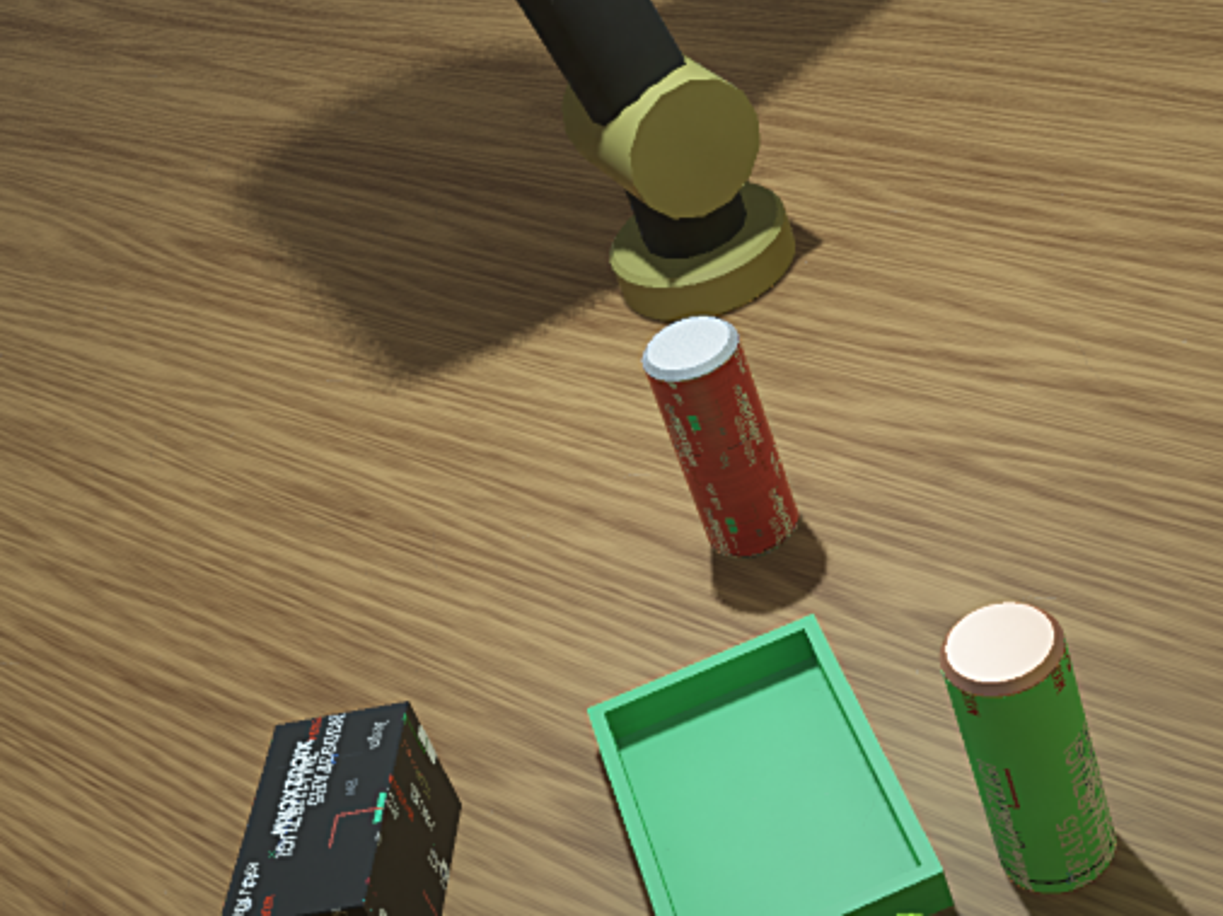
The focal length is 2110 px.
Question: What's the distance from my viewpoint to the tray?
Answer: 1.021 m

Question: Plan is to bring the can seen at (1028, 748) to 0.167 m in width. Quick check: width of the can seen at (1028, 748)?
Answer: 0.052 m

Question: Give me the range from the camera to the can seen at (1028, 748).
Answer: 0.871 m

